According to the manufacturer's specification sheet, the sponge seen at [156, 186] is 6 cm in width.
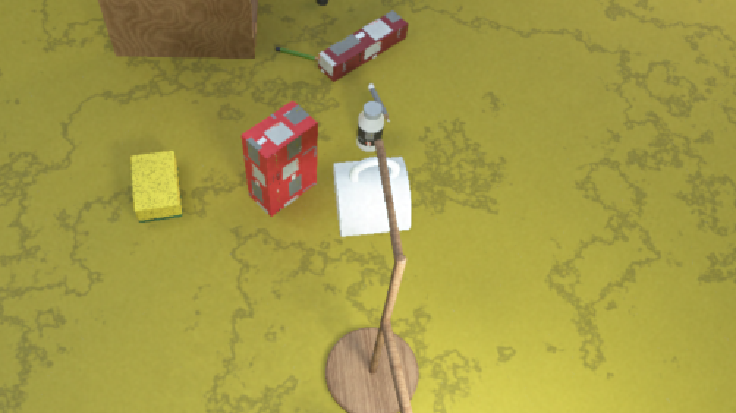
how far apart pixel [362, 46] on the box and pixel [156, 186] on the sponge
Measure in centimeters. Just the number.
39.3

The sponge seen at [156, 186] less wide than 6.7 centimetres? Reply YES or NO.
YES

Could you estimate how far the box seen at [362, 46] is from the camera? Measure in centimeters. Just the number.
112.7

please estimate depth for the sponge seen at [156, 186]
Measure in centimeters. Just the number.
96.7

